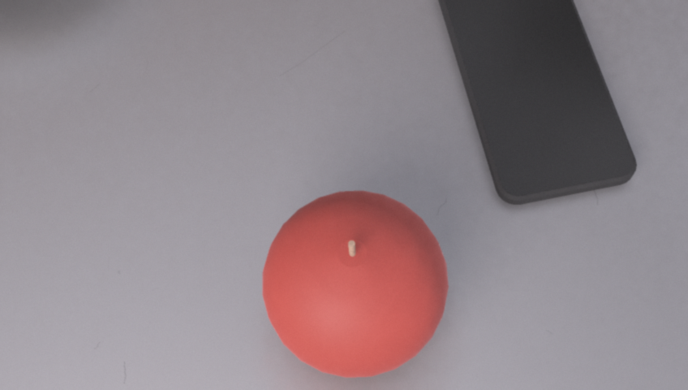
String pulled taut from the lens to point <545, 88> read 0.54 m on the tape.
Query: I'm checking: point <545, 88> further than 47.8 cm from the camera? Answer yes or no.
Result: Yes.
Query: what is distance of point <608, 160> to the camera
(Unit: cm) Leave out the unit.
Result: 51.6
